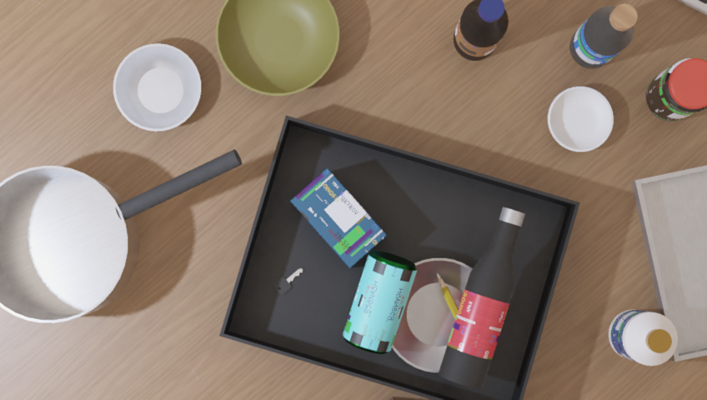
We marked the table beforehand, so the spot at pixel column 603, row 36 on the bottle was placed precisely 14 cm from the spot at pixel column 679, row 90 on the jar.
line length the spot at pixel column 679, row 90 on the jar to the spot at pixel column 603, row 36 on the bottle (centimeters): 14
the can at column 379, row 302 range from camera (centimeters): 203
